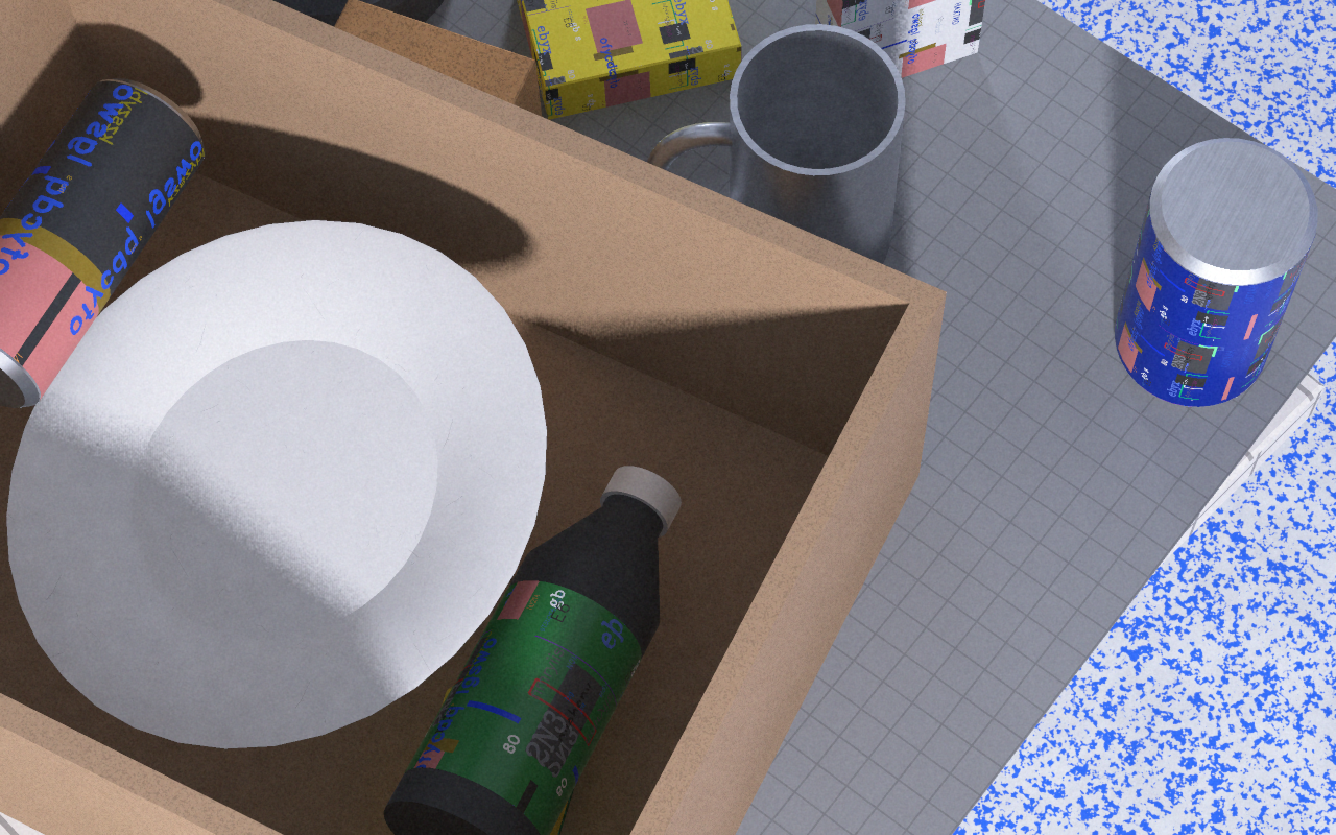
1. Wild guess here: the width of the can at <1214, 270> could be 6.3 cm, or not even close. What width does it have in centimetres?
6.5
